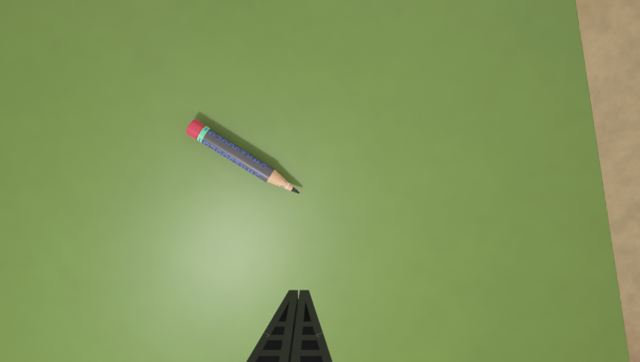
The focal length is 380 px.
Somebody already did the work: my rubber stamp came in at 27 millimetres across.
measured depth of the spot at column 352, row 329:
475 millimetres
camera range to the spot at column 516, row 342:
477 millimetres
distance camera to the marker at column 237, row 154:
404 millimetres
